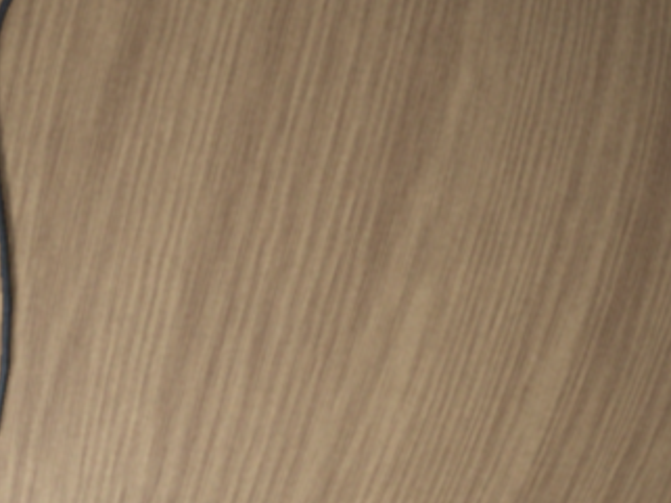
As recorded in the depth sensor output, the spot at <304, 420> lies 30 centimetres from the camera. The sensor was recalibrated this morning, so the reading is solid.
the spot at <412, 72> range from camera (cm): 28.9
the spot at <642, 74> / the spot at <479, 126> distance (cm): 11
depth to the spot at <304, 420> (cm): 30
